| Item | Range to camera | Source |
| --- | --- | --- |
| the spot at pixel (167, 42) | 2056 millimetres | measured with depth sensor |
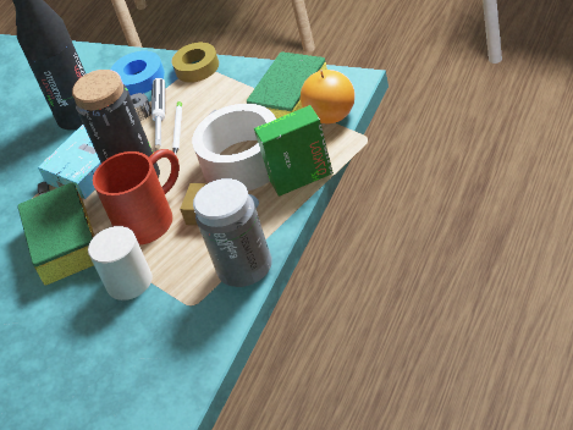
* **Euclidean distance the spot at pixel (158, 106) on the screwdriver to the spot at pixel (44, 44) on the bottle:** 124 millimetres.
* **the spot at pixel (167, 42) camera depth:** 2056 millimetres.
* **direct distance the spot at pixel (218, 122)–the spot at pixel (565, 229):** 721 millimetres.
